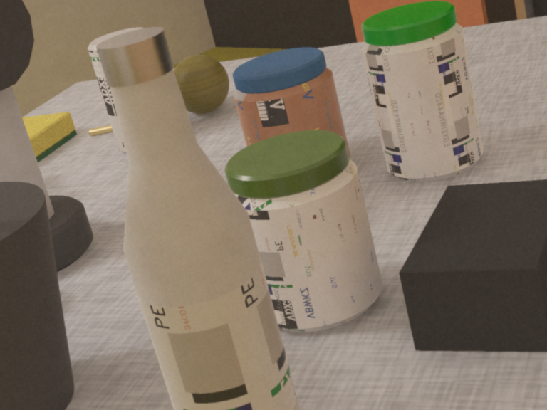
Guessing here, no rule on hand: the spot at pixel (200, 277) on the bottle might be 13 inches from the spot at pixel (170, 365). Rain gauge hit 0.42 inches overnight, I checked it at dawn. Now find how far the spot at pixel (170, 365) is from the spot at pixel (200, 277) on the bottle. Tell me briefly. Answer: Approximately 2 inches.
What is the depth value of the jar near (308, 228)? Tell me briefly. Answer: Maybe 23.9 inches.
